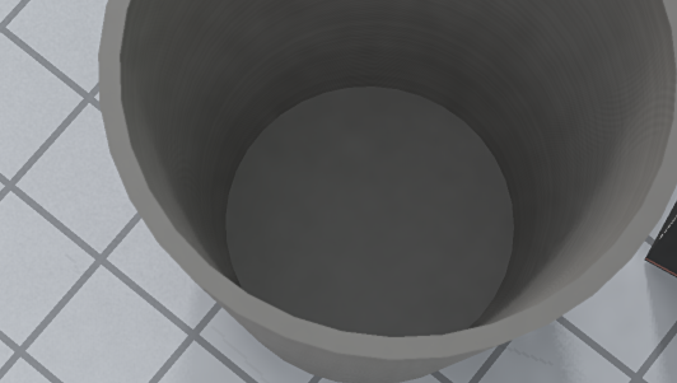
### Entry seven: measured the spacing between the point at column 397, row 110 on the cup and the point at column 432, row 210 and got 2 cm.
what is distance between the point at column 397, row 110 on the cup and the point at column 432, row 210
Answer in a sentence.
In the real scene, the point at column 397, row 110 on the cup and the point at column 432, row 210 are separated by 2 cm, point to point.

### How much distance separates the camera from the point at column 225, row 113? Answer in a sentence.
The point at column 225, row 113 is at a depth of 32 cm.

